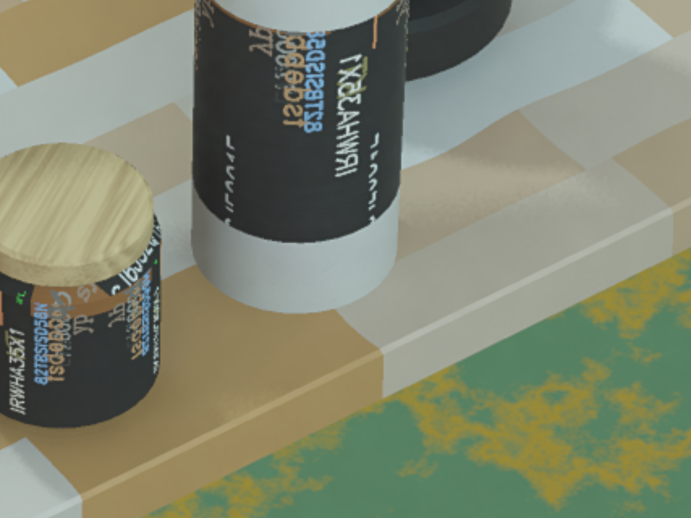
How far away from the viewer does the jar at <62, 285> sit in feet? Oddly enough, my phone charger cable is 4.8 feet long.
~7.8 feet.

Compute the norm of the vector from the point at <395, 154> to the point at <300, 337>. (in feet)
~0.3 feet.

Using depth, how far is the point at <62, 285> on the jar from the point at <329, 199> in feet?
~0.4 feet.

